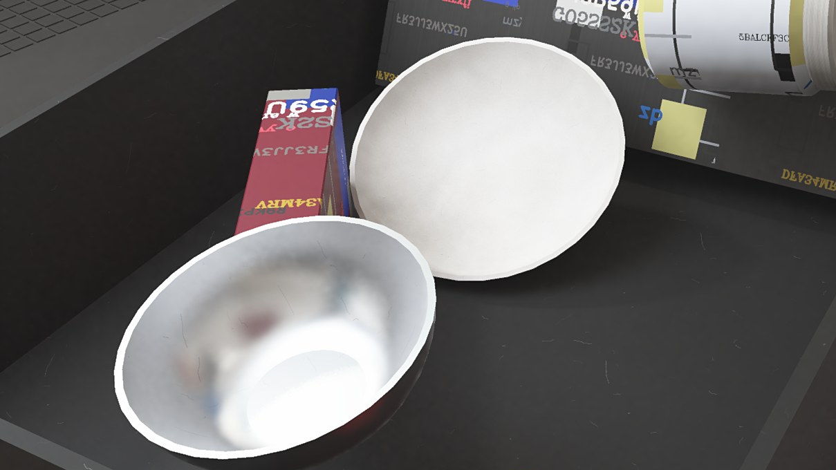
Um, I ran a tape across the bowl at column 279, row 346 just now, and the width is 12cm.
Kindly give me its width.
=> 12cm
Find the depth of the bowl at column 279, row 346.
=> approximately 50cm
